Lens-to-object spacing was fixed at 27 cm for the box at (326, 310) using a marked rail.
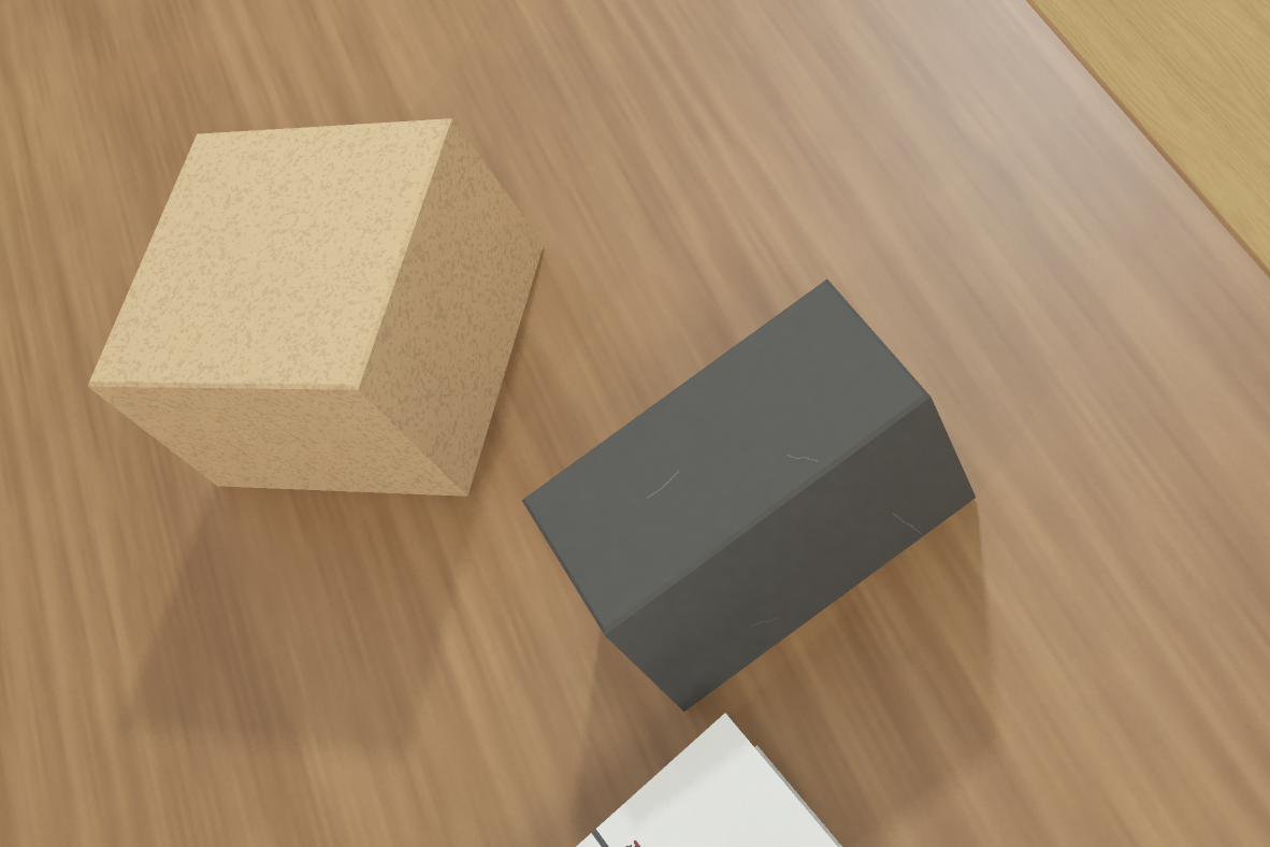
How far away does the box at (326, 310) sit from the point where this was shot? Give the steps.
Depth ≈ 27.0 cm (your figure)
There's nothing to calculate: the depth is 27.0 cm.
